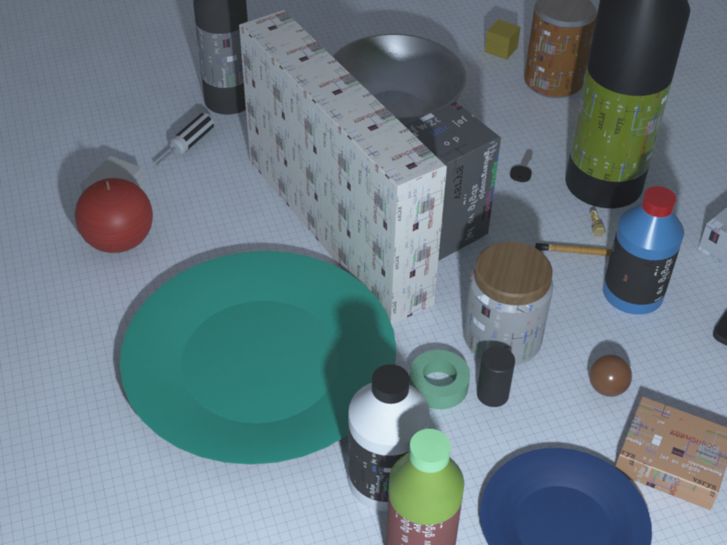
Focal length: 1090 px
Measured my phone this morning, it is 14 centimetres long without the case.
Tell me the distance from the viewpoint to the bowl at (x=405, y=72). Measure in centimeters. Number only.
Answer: 135.7
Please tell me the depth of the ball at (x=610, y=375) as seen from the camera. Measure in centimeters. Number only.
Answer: 100.7
